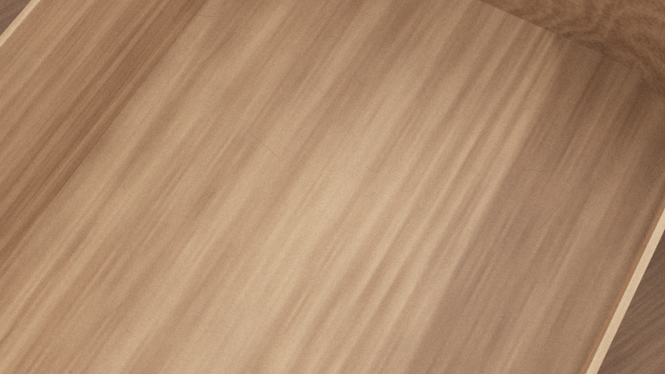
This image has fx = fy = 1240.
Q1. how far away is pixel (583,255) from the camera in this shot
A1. Depth: 39.1 cm.

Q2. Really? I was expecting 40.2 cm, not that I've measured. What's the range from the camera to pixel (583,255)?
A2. It's about 39.1 cm away.

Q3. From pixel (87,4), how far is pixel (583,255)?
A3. About 17.1 cm, straight-line.

